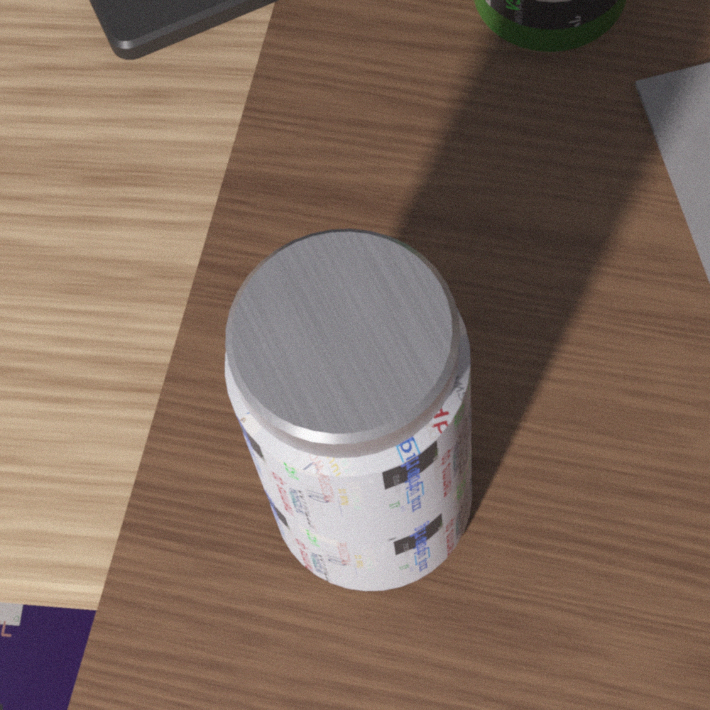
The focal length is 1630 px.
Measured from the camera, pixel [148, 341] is 59.2 centimeters away.
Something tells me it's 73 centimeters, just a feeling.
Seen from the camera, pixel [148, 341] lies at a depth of 59.2 centimeters.
